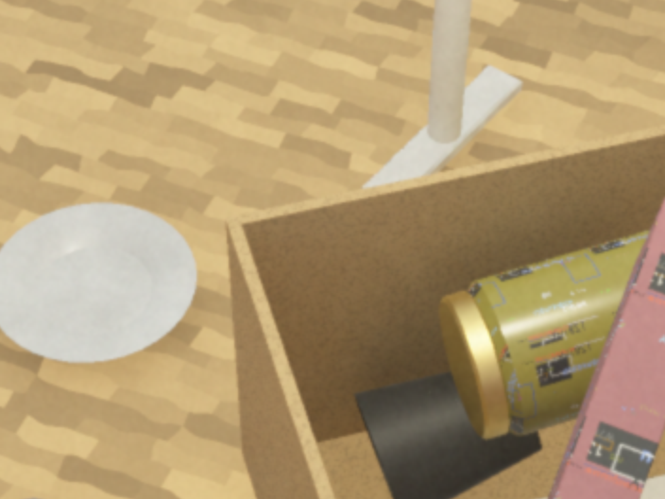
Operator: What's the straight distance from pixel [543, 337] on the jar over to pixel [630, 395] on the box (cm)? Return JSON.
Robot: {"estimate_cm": 11.1}
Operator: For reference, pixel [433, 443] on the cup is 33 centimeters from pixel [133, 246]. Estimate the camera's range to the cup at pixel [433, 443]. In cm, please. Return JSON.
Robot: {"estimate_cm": 102.9}
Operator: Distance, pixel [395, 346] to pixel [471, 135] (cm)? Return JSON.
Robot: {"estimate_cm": 29.1}
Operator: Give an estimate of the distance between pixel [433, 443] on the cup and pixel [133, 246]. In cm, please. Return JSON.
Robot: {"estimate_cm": 33}
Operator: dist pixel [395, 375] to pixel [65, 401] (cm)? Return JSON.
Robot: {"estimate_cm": 23.2}
